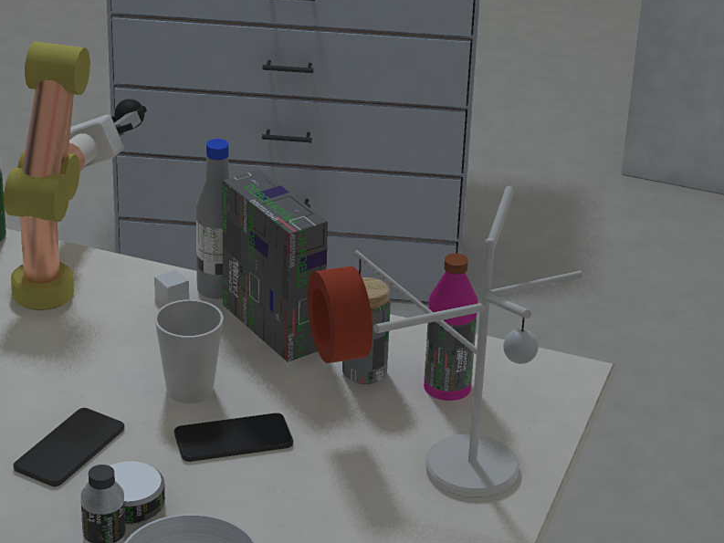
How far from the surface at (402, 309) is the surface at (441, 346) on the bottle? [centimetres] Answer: 187 centimeters
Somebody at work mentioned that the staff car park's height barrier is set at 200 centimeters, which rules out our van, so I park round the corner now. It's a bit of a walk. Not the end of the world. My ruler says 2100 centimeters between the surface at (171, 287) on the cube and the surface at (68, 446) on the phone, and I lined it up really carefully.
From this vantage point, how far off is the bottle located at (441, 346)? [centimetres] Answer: 252 centimeters
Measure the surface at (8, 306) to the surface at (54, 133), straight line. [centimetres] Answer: 26 centimeters
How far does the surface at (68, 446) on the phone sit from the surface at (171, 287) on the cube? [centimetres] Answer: About 35 centimeters, going by the photo. Is 2100 centimeters a typo?
